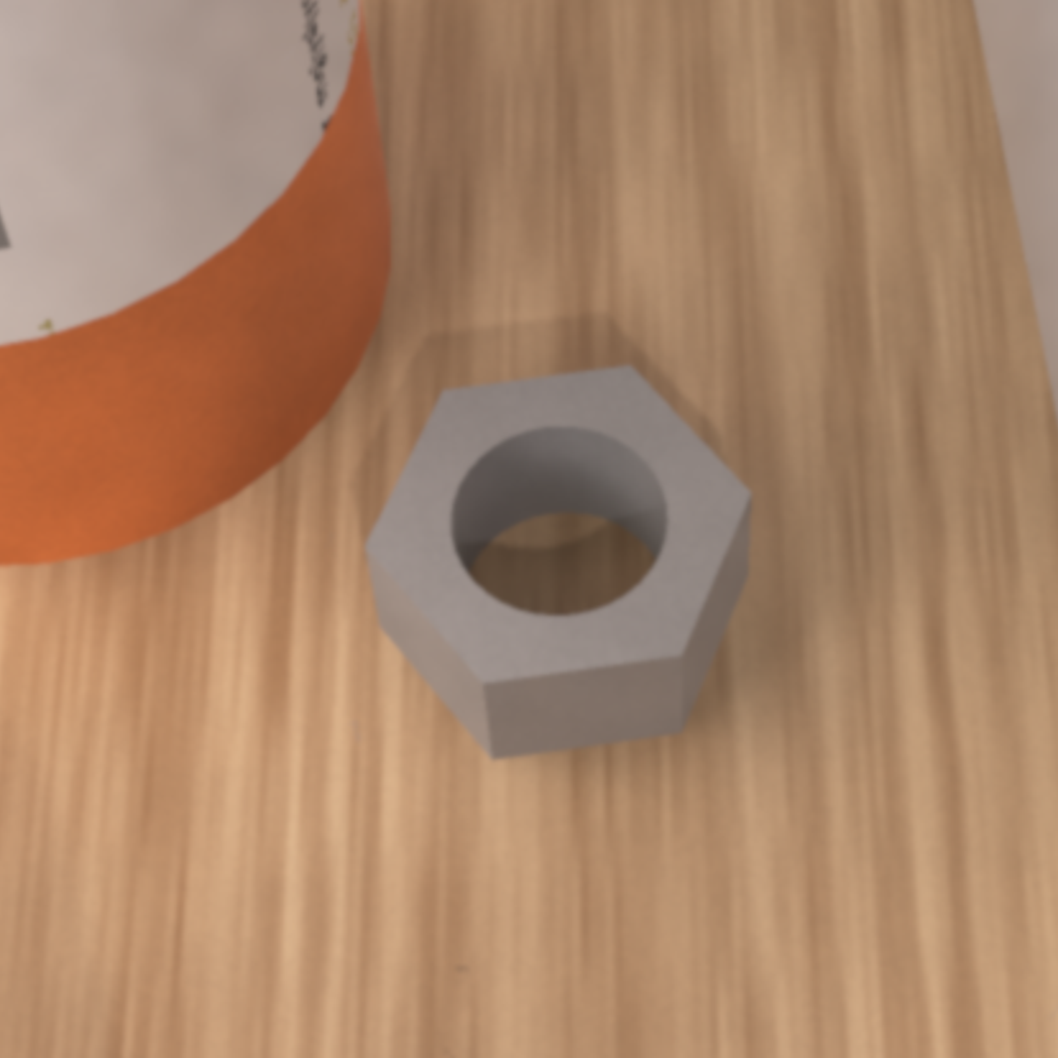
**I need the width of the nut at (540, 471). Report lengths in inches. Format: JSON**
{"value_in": 1.4}

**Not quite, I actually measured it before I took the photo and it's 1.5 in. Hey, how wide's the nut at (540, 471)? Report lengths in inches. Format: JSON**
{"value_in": 1.5}

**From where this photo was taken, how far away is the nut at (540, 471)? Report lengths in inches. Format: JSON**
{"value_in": 12.7}

